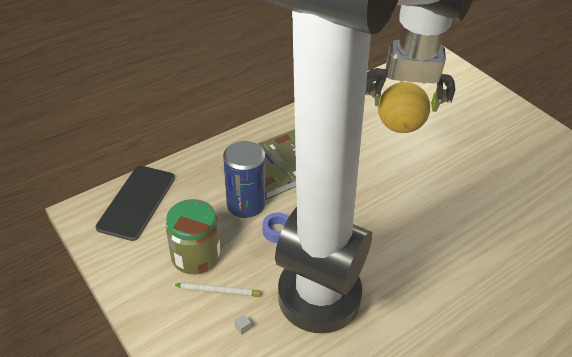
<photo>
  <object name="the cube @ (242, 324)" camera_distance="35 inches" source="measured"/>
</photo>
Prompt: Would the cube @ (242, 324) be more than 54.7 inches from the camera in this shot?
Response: no

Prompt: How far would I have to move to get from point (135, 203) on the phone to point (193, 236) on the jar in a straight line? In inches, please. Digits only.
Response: 7.9

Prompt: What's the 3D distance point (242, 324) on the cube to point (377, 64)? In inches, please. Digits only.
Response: 74

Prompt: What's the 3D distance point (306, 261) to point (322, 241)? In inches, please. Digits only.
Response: 2

